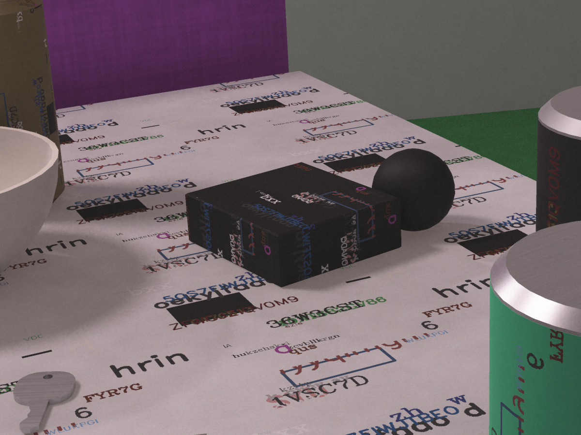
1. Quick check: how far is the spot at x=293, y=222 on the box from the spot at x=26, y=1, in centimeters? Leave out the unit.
20.3
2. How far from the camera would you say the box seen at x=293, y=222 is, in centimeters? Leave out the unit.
59.9
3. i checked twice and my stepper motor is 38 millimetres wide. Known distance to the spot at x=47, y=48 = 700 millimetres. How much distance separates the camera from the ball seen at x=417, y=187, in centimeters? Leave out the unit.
62.8
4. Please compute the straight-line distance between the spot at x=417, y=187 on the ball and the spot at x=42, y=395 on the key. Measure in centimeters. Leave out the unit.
22.4
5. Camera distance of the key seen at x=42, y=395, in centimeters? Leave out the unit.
49.9
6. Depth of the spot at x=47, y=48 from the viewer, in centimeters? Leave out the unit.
70
